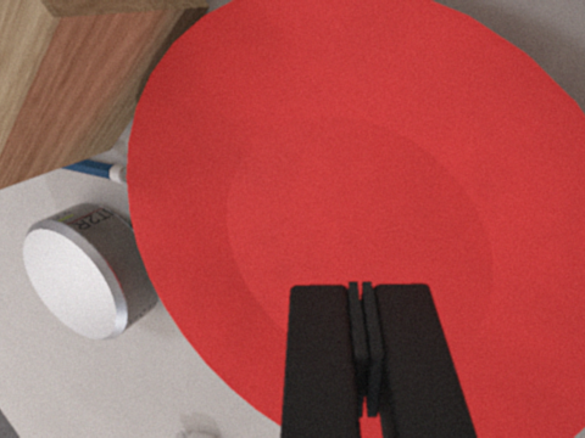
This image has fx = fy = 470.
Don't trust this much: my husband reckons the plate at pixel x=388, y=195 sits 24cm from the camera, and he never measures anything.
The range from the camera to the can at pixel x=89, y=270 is 28cm.
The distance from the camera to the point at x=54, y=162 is 24cm.
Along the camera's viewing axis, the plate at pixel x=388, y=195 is 19cm out.
